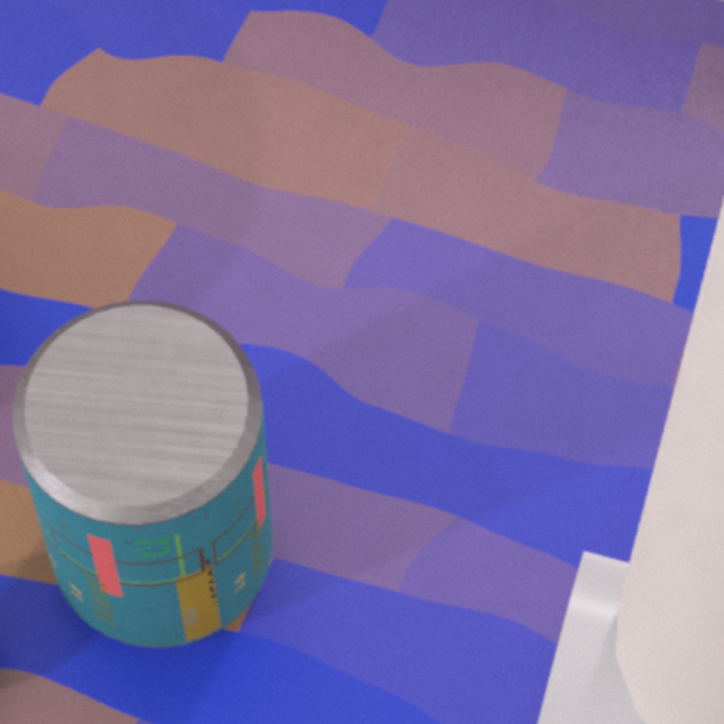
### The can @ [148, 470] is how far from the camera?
The camera sees the can @ [148, 470] at a depth of 69.3 centimeters.

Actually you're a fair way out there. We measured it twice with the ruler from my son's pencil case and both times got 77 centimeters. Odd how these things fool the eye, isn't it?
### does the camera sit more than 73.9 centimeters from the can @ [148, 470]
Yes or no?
Yes.

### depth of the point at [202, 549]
Measured from the camera, the point at [202, 549] is 79.9 centimeters away.

